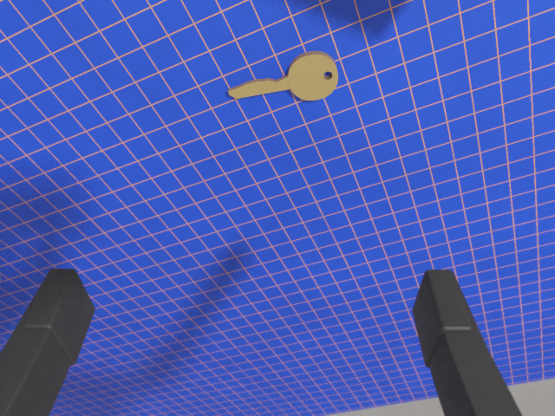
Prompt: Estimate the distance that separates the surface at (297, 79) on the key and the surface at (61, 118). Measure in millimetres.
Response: Somewhere around 118 millimetres.

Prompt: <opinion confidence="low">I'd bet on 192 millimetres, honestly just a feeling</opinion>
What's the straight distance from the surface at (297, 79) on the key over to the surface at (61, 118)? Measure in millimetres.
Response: Roughly 118 millimetres.

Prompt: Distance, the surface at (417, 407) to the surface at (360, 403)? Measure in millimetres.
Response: Just about 2483 millimetres.

